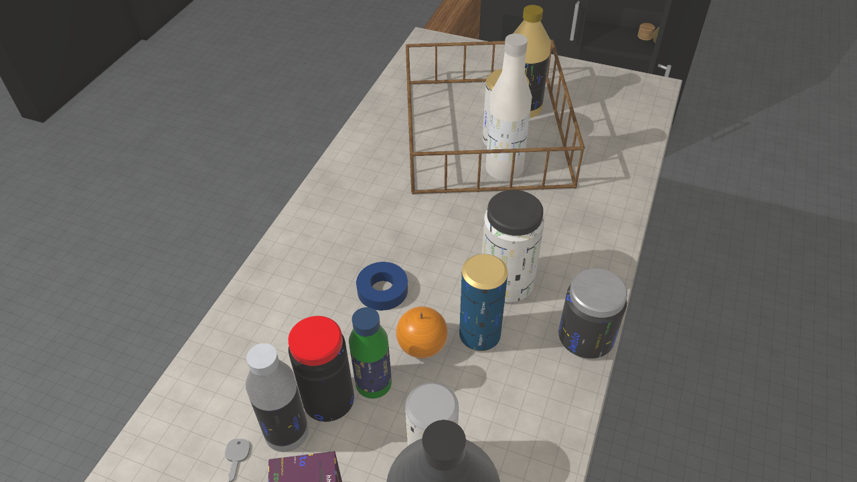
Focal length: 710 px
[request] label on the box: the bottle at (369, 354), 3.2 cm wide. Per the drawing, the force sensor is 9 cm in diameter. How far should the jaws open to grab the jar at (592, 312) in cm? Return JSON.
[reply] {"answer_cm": 5.1}
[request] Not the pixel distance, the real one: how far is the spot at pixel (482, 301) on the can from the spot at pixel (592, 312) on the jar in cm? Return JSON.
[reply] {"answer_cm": 9.7}
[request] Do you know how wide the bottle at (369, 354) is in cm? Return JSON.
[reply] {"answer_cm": 3.2}
